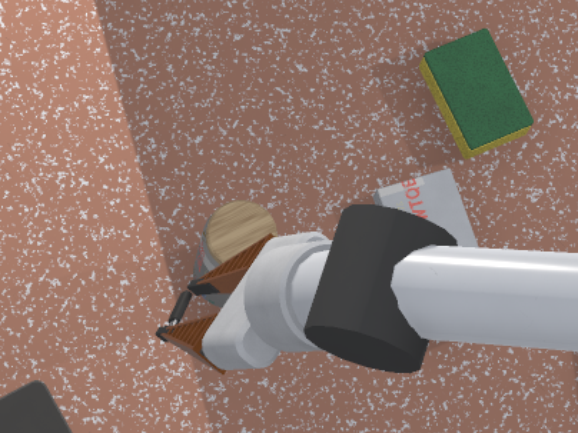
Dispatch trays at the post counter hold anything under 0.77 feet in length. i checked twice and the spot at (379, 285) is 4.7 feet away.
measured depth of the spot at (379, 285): 4.7 feet
